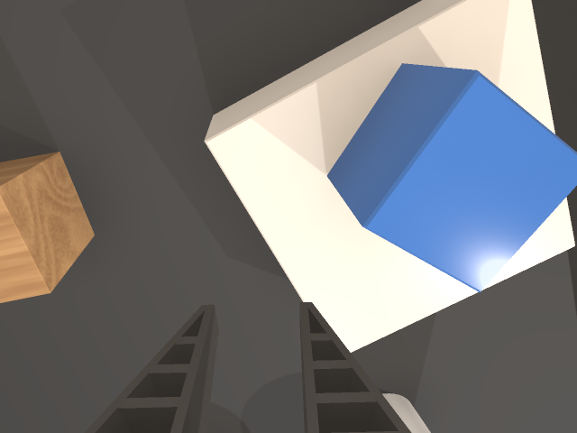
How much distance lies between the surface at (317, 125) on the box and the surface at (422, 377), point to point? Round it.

The Euclidean distance from the surface at (317, 125) on the box to the surface at (422, 377) measures 28 centimeters.

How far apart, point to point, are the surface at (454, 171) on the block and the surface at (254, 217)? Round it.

The vector from the surface at (454, 171) on the block to the surface at (254, 217) has a length of 9 centimeters.

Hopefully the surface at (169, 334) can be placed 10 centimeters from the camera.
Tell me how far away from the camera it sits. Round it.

In camera coordinates, the surface at (169, 334) has a depth of 29 centimeters.

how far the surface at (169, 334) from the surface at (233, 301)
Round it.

The vector from the surface at (169, 334) to the surface at (233, 301) has a length of 6 centimeters.

